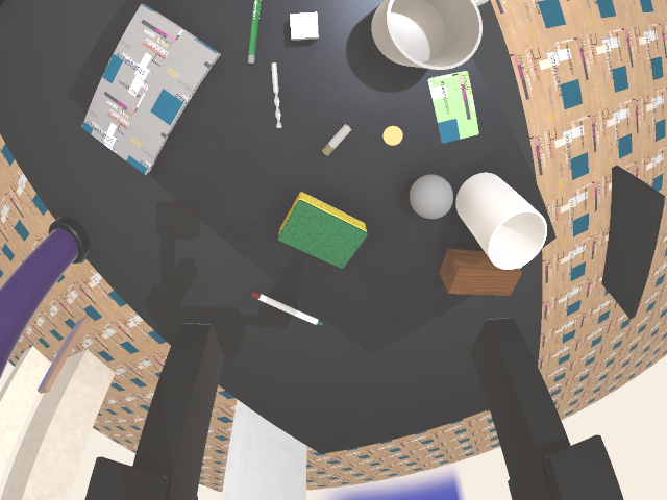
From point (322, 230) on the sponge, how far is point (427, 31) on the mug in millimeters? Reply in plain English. Between point (322, 230) on the sponge and point (427, 31) on the mug, the distance is 280 mm.
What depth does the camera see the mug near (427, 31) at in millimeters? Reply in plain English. The depth of the mug near (427, 31) is 290 mm.
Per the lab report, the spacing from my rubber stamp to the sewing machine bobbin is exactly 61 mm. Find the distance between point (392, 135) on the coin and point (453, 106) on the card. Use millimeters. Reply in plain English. The direct distance between point (392, 135) on the coin and point (453, 106) on the card works out to 88 mm.
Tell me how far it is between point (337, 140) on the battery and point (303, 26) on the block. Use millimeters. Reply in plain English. A string stretched from point (337, 140) on the battery to point (303, 26) on the block would measure 139 mm.
